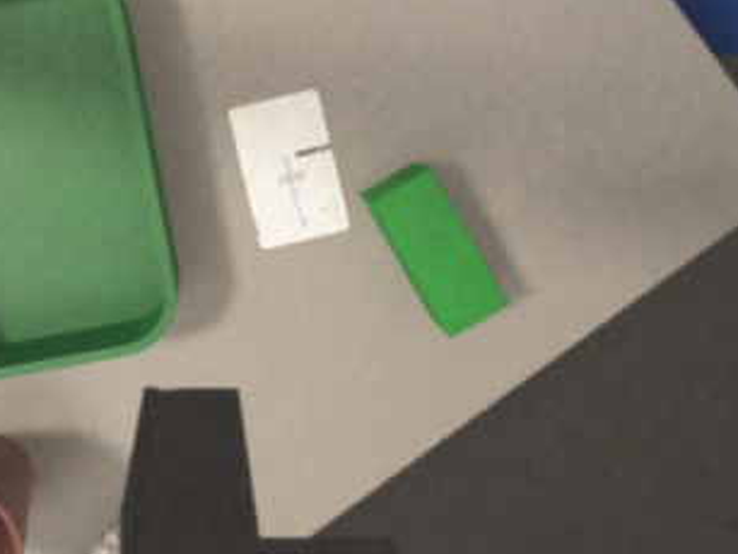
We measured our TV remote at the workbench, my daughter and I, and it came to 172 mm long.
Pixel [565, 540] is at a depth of 1490 mm.
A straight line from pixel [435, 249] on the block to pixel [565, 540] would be 1147 mm long.
